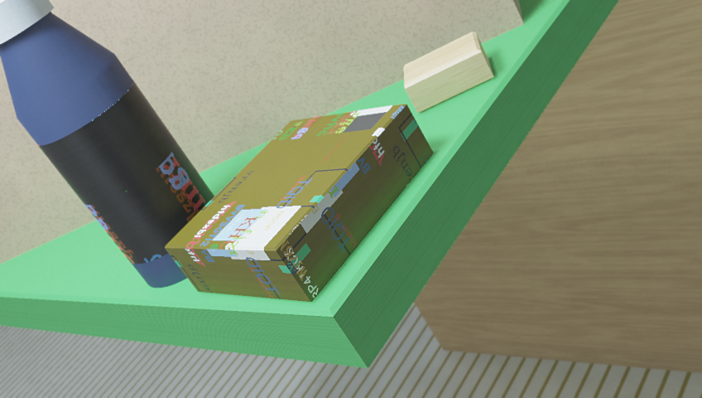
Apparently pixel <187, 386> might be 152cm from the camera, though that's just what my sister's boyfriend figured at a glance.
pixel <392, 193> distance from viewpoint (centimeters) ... 34
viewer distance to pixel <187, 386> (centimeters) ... 191.5
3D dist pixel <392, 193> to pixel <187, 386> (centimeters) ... 167.4
